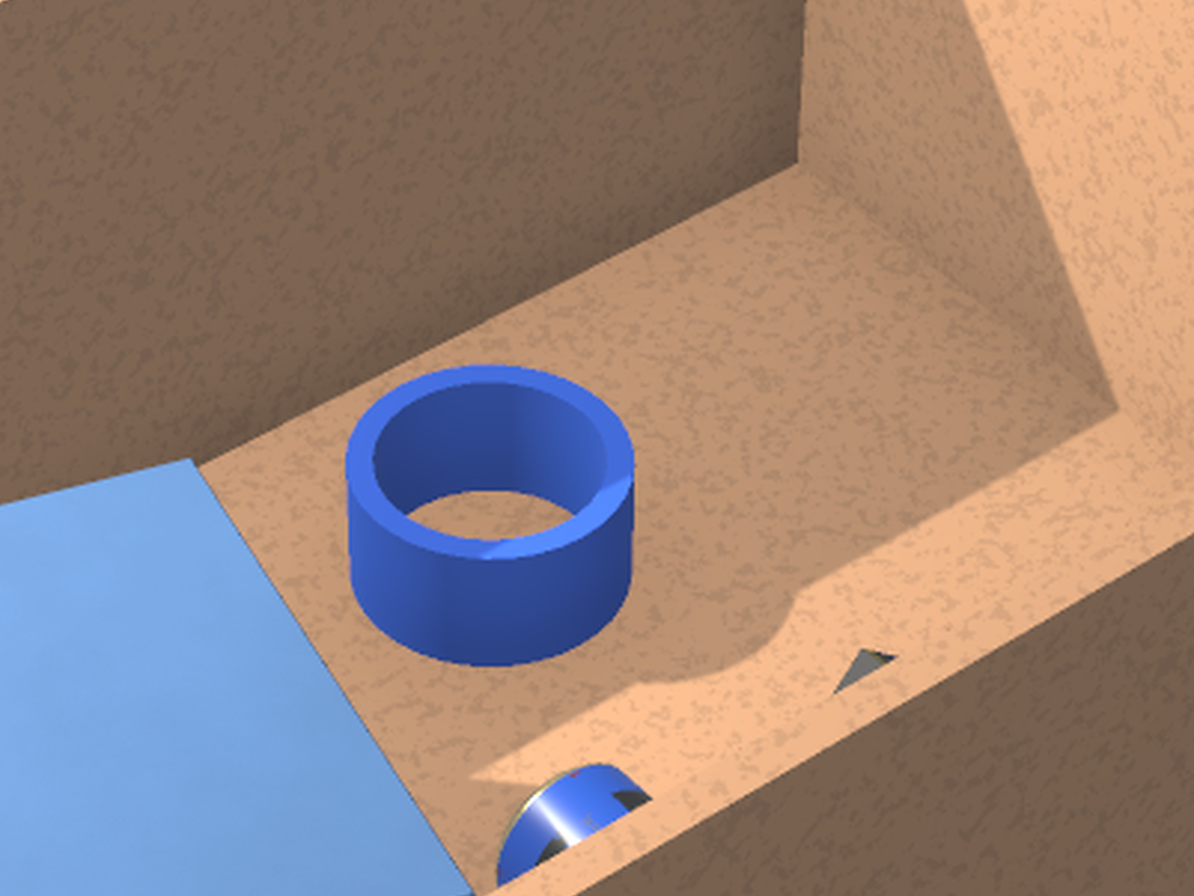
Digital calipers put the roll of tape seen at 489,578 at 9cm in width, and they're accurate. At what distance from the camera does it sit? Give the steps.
Actual size = 9.0 cm (given)
Opposite edges: (349, 514), (632, 514)
Apparent size = 632 - 349 = 283 px
Focal length ≈ 4640 px
Distance from the camera = focal length × actual size / apparent size = 4640 × 9.0 / 283 = 147.6 cm
